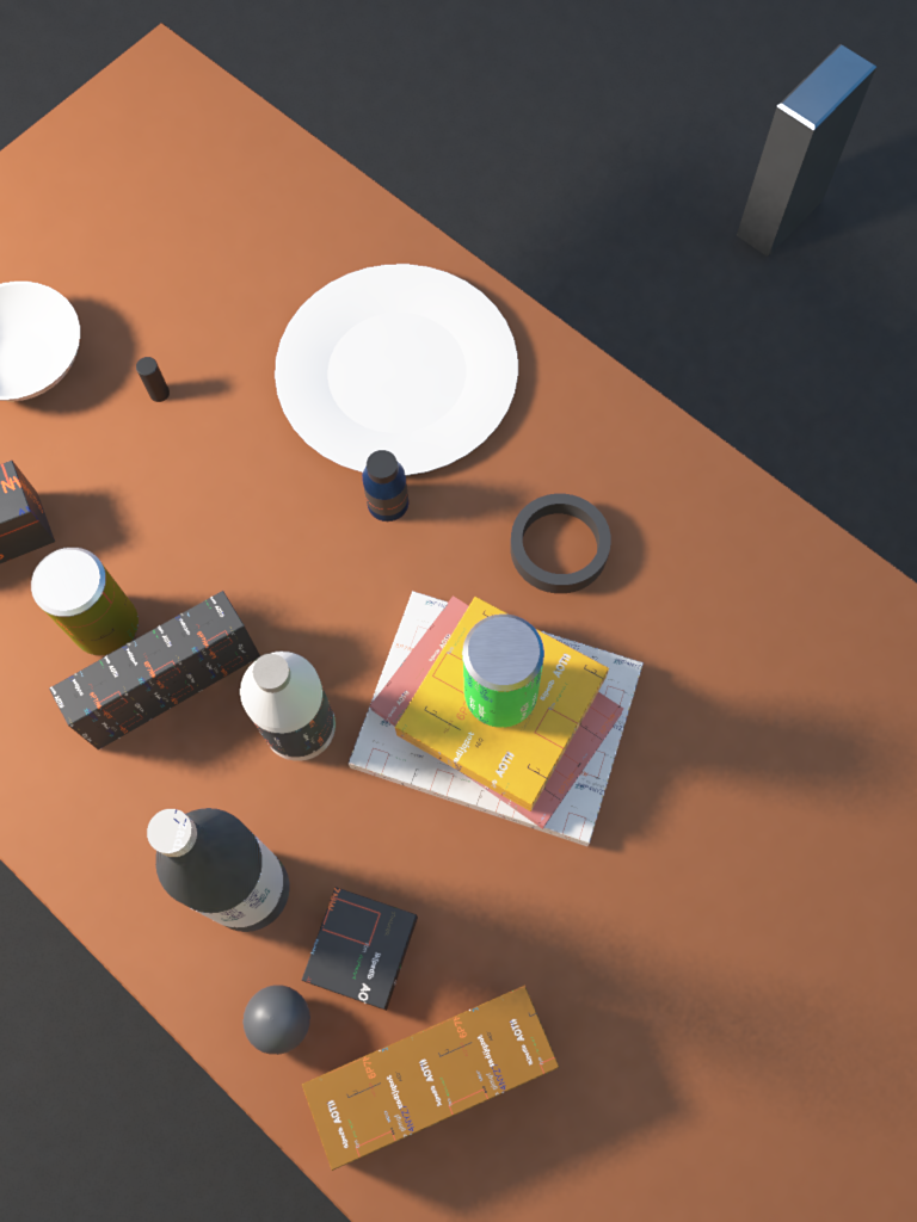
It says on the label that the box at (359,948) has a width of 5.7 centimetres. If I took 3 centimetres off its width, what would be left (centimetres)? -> Going by the figure you gave, it's 2.7 centimetres.
